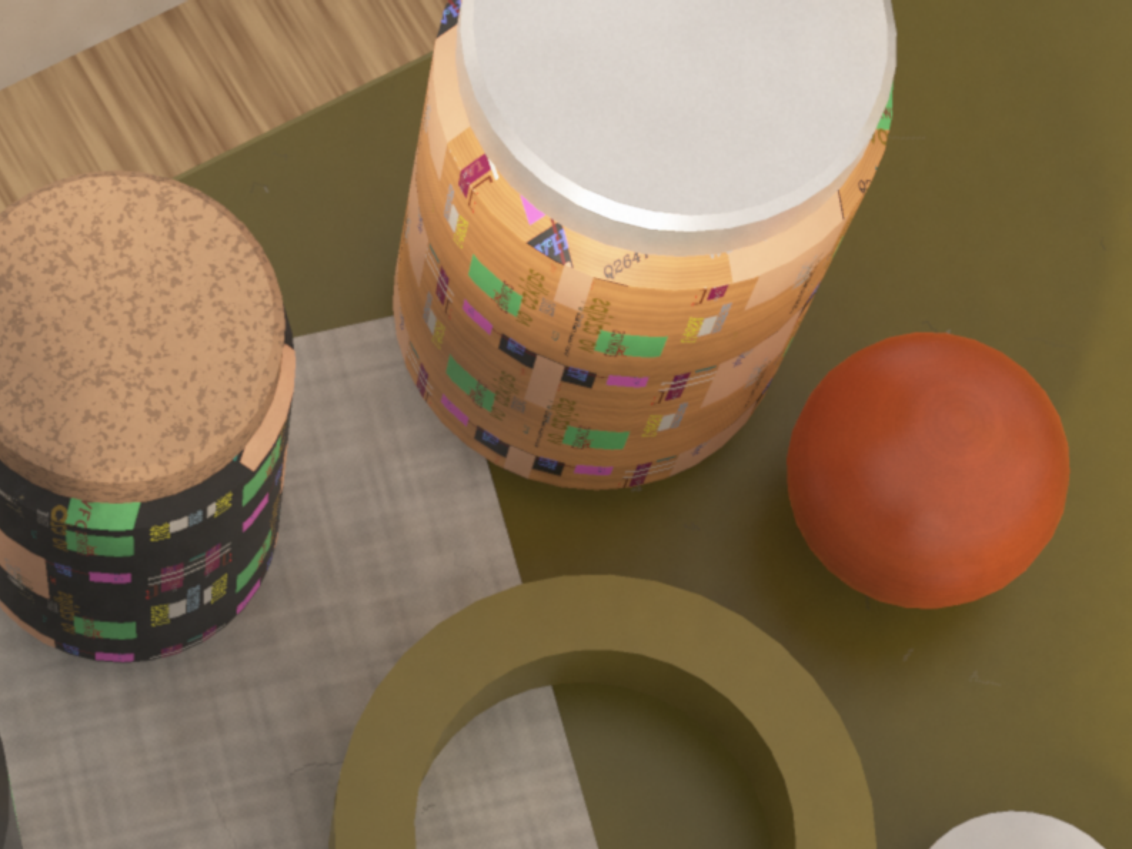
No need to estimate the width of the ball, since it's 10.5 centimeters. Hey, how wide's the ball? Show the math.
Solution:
True span ≈ 10.5 cm (from the question)
Answer: 10.5 cm
